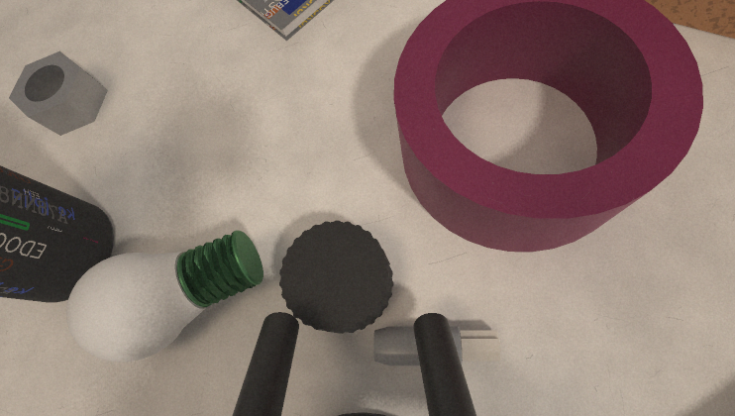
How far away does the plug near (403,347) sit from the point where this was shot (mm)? 155 millimetres.
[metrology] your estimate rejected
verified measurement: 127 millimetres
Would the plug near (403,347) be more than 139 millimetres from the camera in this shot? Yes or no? No.
